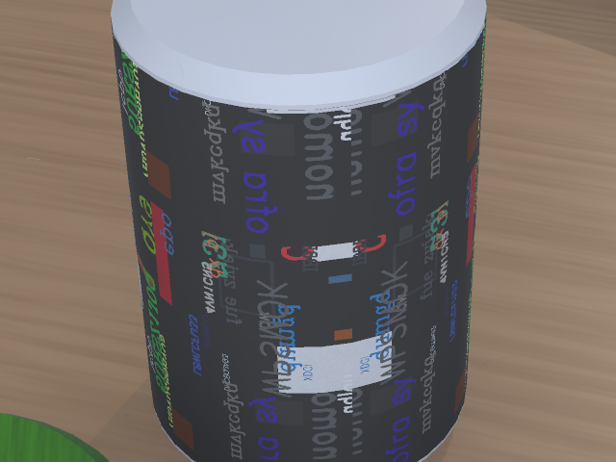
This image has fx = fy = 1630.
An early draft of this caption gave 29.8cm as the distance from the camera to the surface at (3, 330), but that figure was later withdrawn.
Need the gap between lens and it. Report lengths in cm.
~40.7cm
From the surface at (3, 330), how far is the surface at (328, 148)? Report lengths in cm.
~14cm
